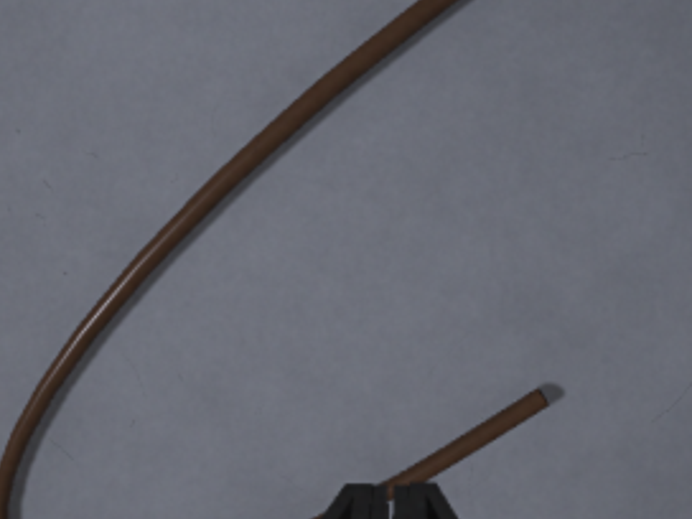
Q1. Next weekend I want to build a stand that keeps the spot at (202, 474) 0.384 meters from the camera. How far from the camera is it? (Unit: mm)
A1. Around 249 millimeters.

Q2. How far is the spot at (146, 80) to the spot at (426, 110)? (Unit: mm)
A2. Around 79 millimeters.

